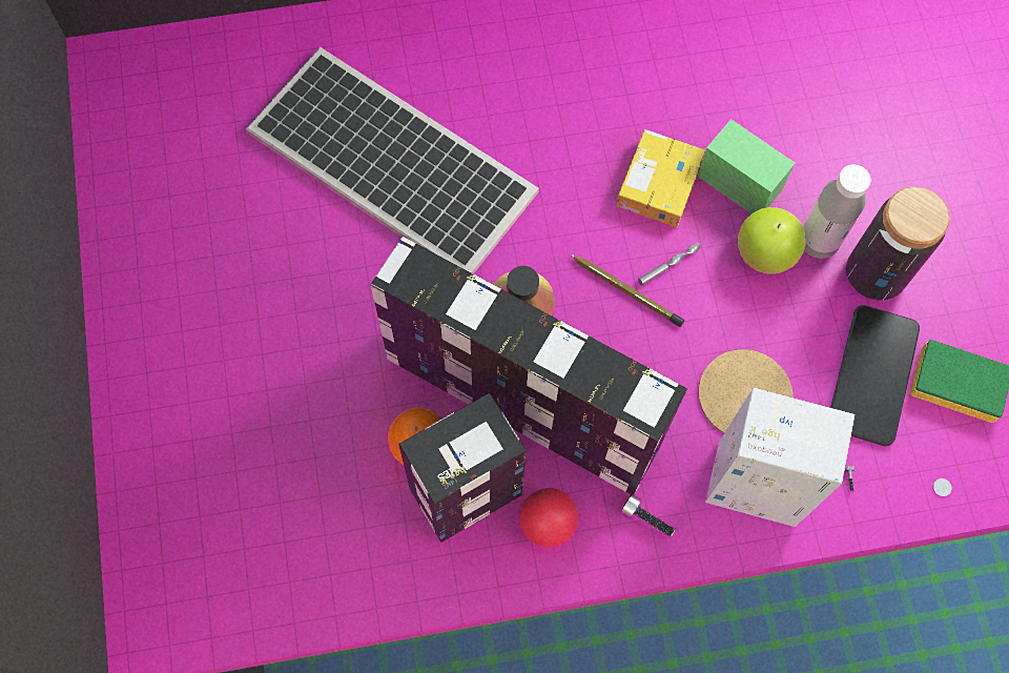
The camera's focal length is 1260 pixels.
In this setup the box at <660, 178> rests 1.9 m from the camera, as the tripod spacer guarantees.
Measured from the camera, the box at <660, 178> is 1.9 m away.
